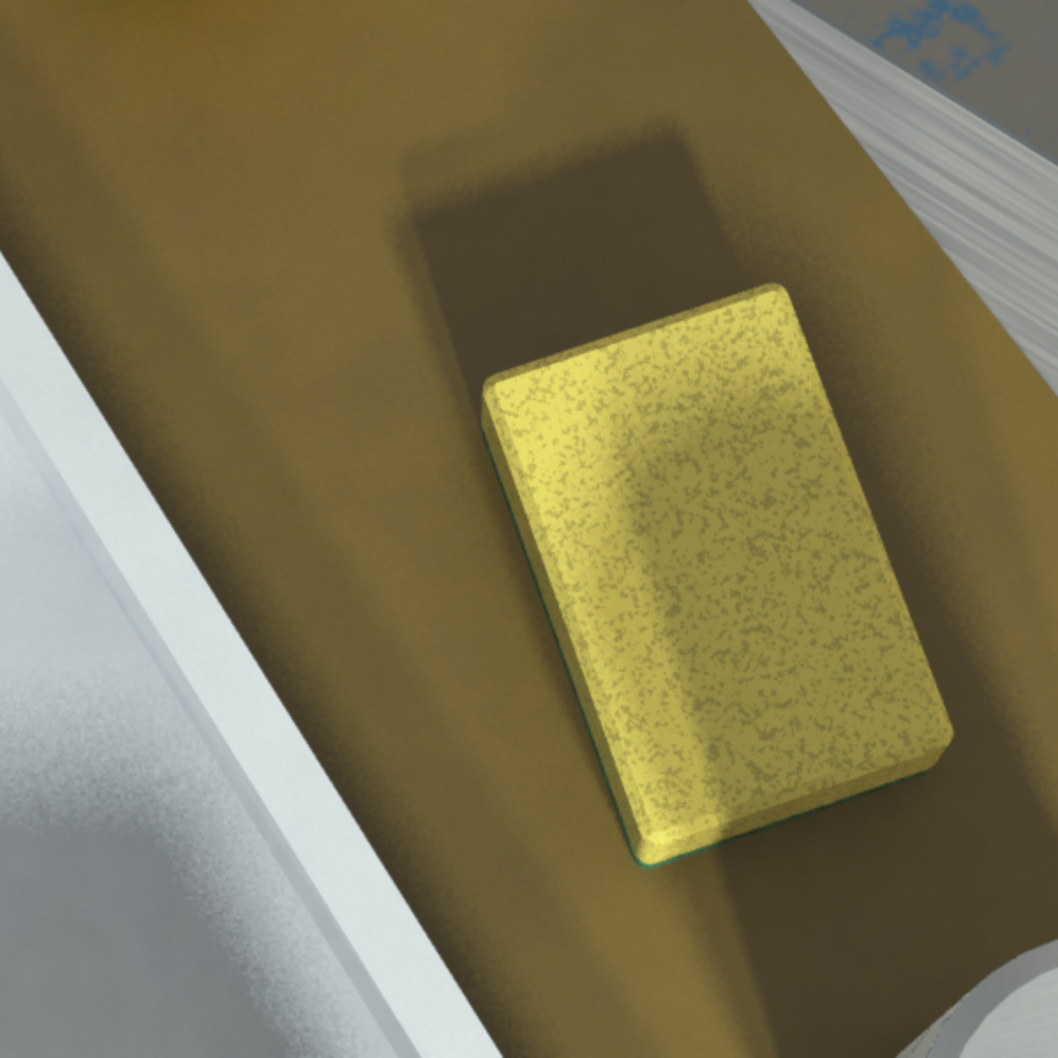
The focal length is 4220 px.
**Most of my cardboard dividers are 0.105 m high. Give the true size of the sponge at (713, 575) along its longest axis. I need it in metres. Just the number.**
0.089

